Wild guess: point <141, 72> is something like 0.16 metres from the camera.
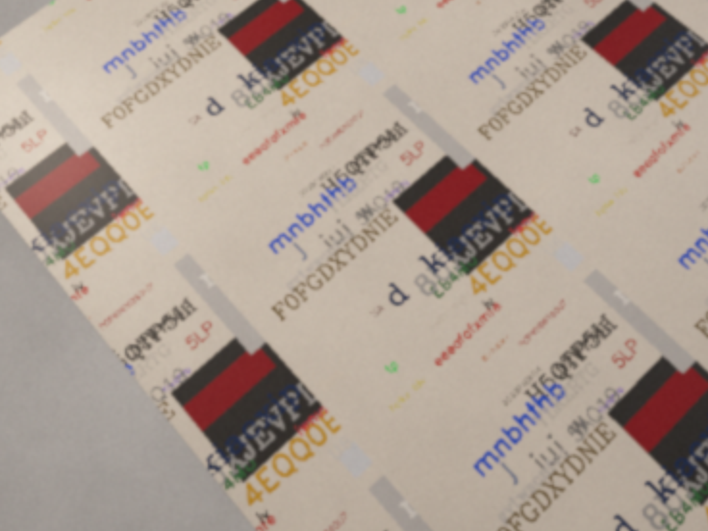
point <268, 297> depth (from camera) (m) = 0.205
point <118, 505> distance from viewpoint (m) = 0.189
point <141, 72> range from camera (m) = 0.228
